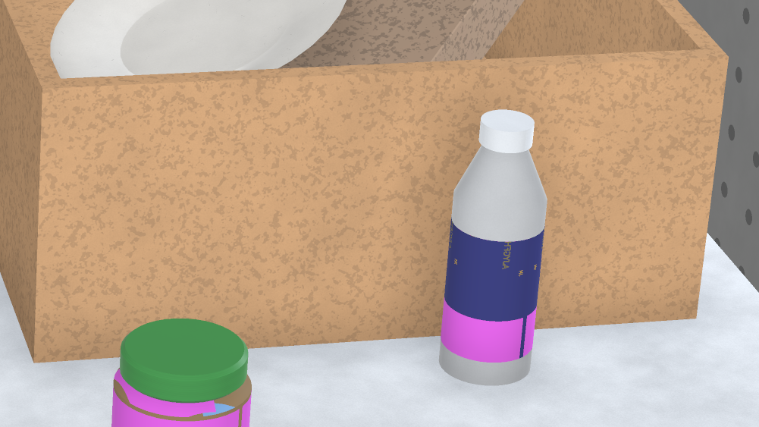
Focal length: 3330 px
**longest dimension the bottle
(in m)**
I make the bottle about 0.16 m.

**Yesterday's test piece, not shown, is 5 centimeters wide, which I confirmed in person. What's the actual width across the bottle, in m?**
The bottle: about 0.05 m.

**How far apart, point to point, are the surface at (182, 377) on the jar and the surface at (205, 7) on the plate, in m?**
roughly 0.49 m

